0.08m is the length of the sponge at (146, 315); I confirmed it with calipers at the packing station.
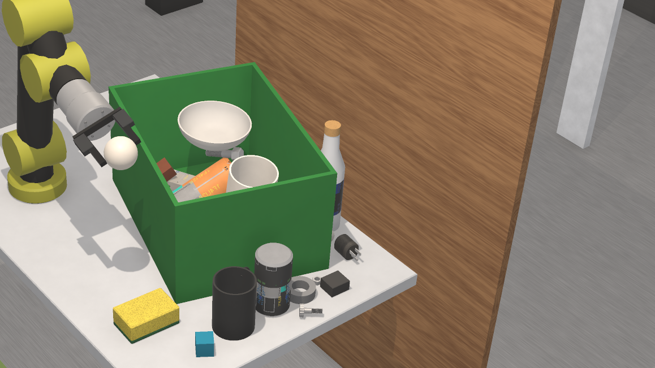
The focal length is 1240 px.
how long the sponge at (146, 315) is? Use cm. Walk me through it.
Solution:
Actual size = 8.0 cm (your figure)
There's nothing to calculate: the length is 8.0 cm.
